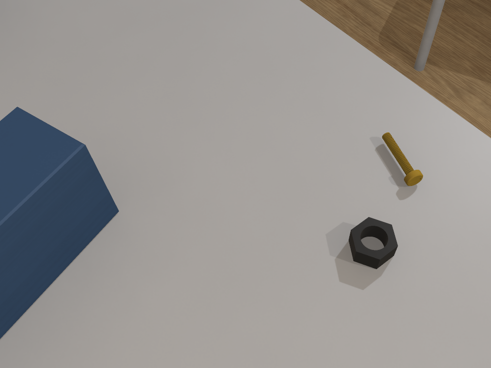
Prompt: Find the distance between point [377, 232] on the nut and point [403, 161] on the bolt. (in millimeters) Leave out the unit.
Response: 36

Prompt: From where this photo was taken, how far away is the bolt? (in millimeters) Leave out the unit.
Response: 219

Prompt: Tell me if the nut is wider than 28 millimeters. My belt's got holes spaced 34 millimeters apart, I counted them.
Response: Nope.

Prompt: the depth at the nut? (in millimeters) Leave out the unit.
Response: 203

